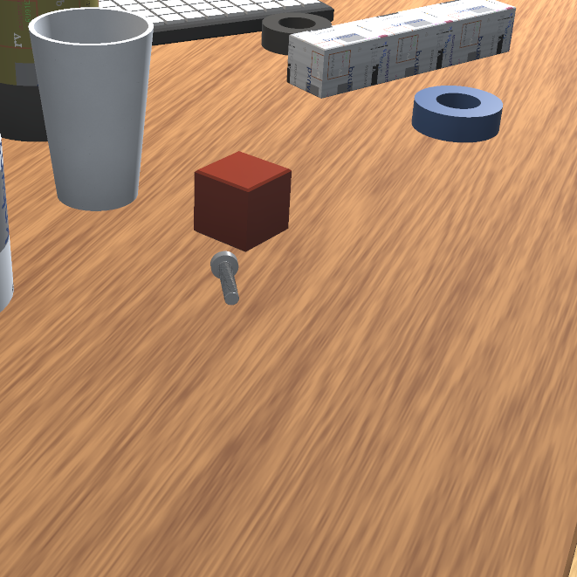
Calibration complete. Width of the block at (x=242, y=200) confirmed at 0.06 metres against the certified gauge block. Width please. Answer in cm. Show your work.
Physical span = 6.0 cm, as given
Answer: 6.0 cm
